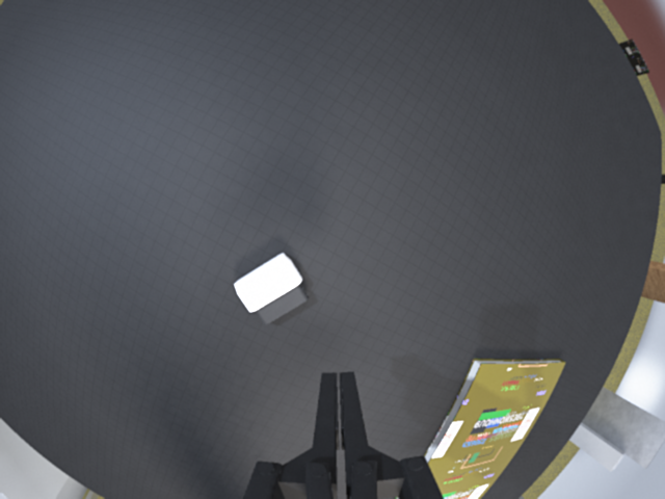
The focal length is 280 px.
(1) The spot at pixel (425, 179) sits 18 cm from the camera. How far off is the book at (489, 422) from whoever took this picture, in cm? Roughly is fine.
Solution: 22 cm.
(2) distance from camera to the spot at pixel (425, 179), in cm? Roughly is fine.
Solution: 18 cm.
